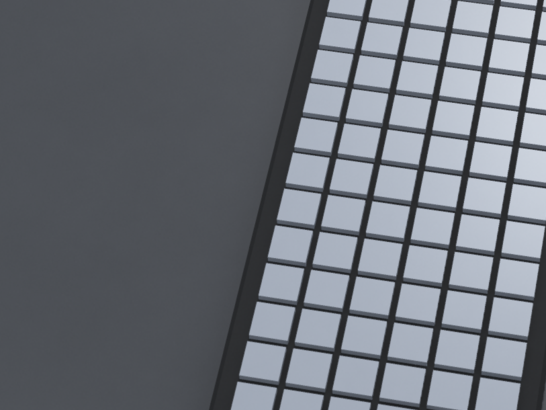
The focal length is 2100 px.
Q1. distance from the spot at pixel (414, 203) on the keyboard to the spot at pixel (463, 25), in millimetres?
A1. 96 millimetres

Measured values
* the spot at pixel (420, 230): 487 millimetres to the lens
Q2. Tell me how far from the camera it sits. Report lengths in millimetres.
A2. 487 millimetres

